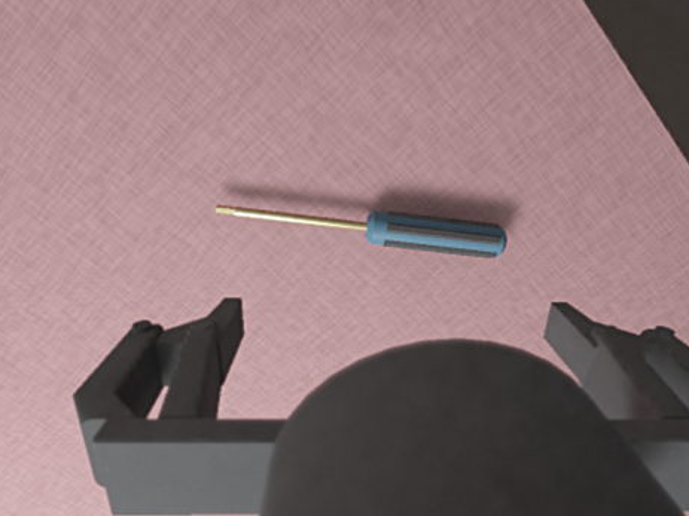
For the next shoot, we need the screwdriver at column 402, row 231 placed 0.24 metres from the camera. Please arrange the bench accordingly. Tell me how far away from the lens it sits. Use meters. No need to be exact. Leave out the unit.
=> 0.23
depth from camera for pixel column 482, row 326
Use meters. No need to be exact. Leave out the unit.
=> 0.27
